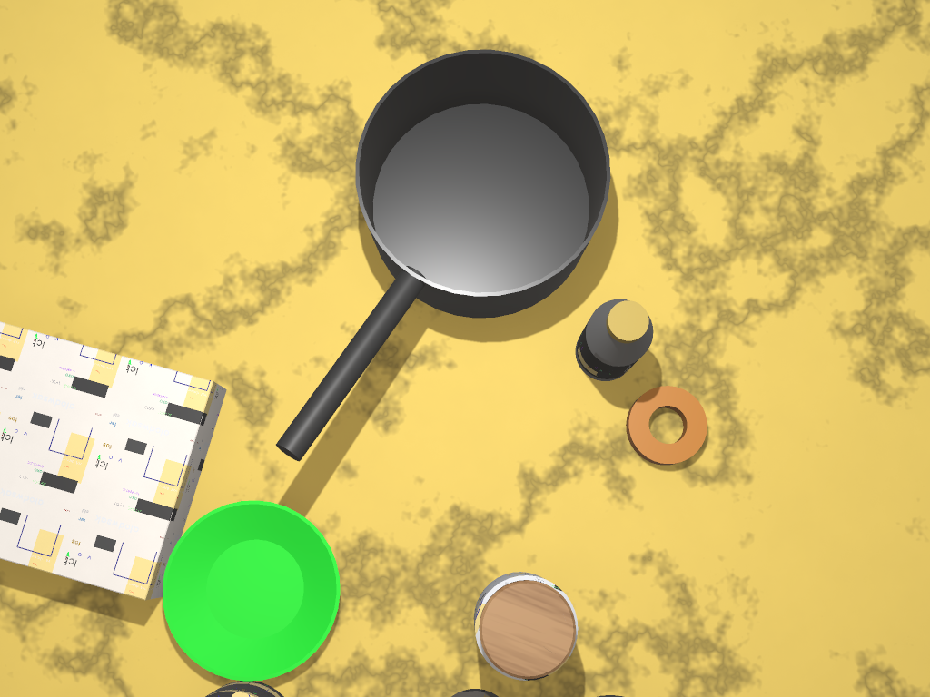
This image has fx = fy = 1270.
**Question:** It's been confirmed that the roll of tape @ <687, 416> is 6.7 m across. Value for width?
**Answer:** Roughly 6.7 cm. The 6.7 m figure must have the wrong number or unit.

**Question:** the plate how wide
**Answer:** 14.5 cm

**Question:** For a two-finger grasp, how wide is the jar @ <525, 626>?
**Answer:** 7.5 cm

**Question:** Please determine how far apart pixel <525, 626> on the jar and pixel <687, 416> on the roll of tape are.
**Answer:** 24.4 cm

